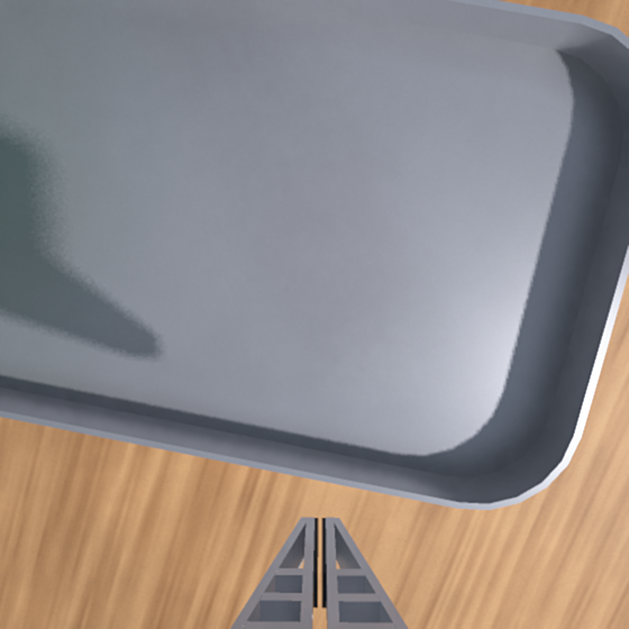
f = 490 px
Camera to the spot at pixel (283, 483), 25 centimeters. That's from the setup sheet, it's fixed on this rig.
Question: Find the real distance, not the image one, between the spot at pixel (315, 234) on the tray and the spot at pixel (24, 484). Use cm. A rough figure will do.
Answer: It comes to 20 centimeters.

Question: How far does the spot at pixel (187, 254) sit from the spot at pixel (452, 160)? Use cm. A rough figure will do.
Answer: It comes to 13 centimeters.

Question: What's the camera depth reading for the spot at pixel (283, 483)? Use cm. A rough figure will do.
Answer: That's 25 centimeters.

